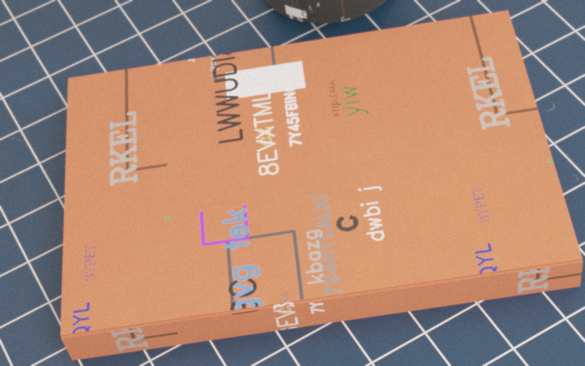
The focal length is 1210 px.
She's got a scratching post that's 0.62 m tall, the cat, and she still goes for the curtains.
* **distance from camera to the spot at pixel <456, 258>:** 0.5 m
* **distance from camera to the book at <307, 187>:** 0.53 m
